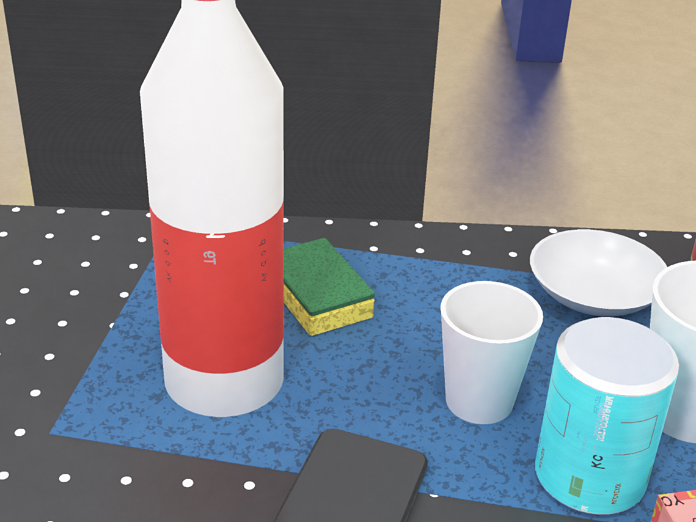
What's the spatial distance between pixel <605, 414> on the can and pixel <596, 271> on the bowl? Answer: Approx. 29 centimetres
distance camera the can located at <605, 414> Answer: Approx. 64.6 centimetres
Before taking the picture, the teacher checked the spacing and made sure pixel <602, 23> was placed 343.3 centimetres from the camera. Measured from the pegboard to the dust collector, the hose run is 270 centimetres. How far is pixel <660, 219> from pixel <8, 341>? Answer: Approx. 192.3 centimetres
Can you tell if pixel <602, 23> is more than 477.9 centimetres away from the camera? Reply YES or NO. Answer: NO
